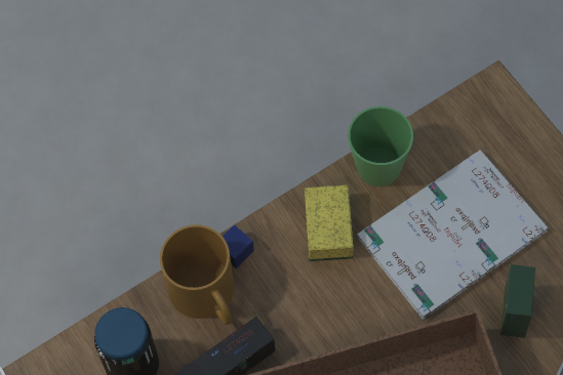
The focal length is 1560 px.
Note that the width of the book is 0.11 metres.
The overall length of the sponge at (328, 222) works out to 0.07 metres.
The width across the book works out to 0.11 metres.
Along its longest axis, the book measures 0.16 metres.
